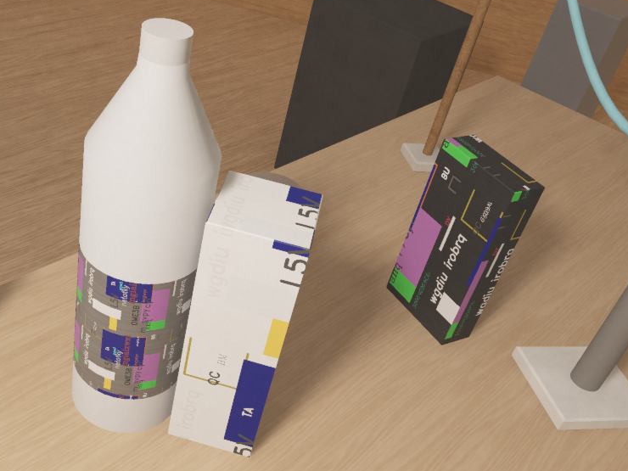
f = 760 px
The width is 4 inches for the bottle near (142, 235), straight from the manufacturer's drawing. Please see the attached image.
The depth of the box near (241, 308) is 25 inches.
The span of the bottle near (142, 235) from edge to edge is 4 inches.
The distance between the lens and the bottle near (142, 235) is 24 inches.
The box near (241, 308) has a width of 3 inches.
